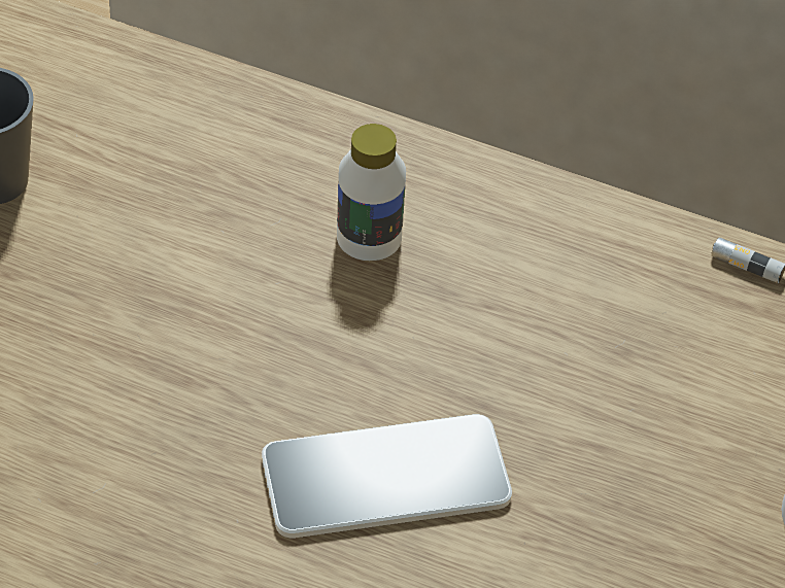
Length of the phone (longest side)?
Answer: About 0.15 m.
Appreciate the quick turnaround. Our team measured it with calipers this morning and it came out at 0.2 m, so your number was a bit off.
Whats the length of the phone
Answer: That's given as 0.2 m.
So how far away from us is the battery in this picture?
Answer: That's 1.99 m.
